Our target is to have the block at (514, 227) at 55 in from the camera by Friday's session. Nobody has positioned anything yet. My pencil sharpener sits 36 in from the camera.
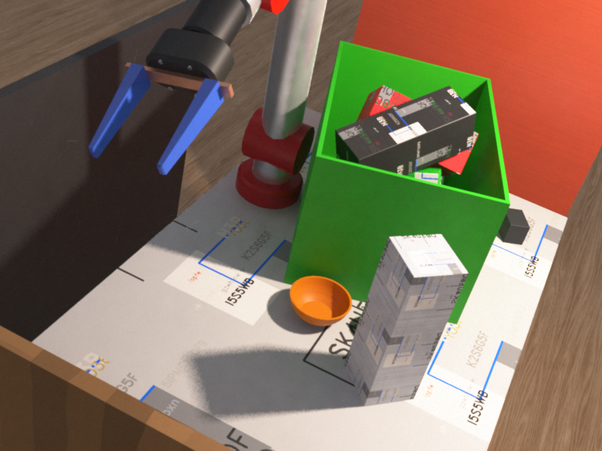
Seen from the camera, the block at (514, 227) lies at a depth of 52.9 in.
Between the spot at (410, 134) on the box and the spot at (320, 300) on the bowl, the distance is 10.4 in.
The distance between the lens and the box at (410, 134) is 42.9 in.
